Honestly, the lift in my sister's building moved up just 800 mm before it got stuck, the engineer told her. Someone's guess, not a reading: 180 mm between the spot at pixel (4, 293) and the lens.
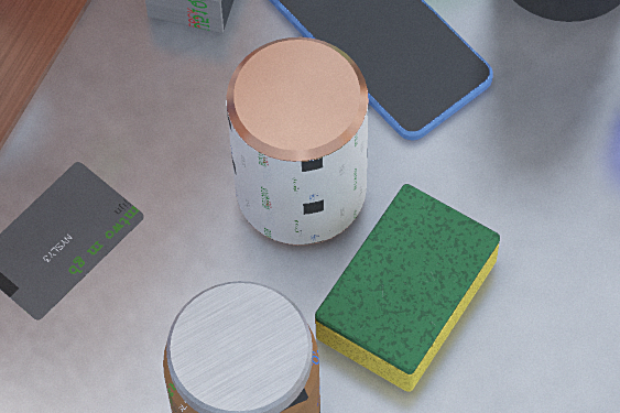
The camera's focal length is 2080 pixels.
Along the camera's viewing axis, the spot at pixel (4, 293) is 1152 mm out.
